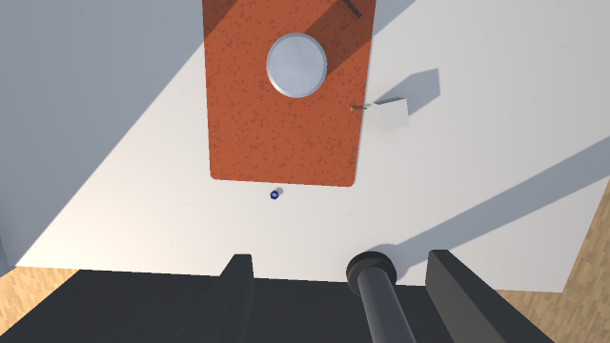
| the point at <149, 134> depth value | 0.45 m |
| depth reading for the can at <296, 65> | 0.3 m |
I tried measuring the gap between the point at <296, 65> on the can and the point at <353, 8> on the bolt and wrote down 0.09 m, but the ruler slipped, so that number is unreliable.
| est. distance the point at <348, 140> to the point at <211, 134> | 0.22 m |
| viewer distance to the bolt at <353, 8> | 0.38 m |
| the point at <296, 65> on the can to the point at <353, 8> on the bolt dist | 0.16 m |
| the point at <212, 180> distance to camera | 0.47 m |
